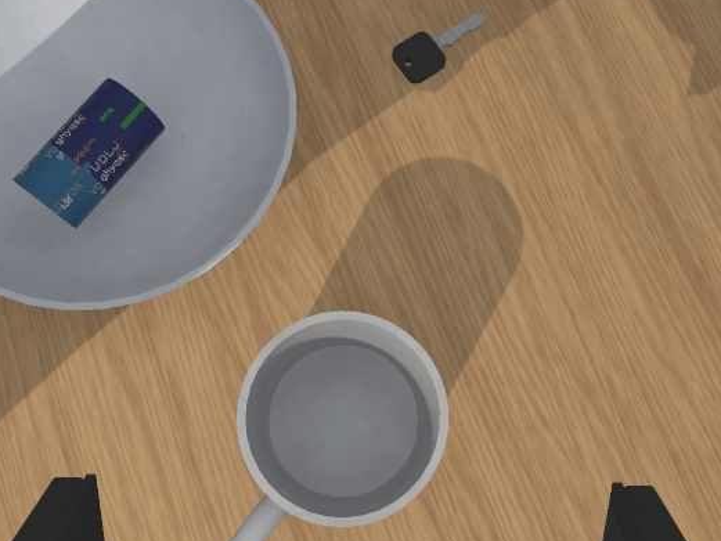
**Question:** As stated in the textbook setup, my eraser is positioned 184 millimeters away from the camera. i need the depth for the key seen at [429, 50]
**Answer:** 355 millimeters

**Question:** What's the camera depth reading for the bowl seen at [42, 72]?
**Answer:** 341 millimeters

